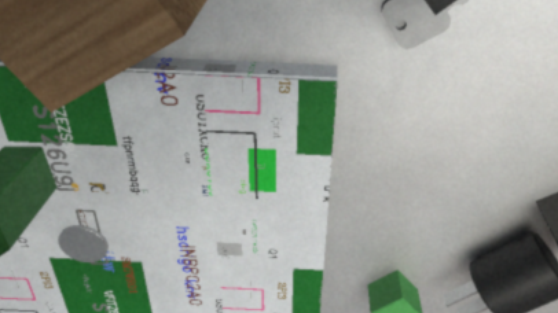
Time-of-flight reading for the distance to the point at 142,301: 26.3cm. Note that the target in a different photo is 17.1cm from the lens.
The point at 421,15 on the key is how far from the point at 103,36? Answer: I get 10.7cm.
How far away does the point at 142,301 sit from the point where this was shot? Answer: The stated value is 26.3cm.
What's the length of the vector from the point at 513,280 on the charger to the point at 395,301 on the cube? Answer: 5.5cm
